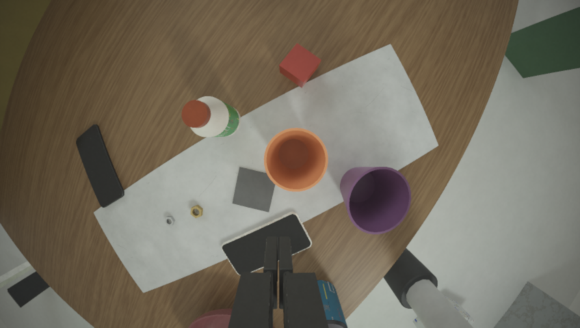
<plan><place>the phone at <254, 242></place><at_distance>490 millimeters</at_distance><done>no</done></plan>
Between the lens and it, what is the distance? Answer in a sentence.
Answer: Relative to the camera, the phone at <254, 242> sits at a depth of 408 millimeters.
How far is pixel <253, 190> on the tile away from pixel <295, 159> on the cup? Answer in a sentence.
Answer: As the crow flies, pixel <253, 190> on the tile to pixel <295, 159> on the cup is 85 millimeters.
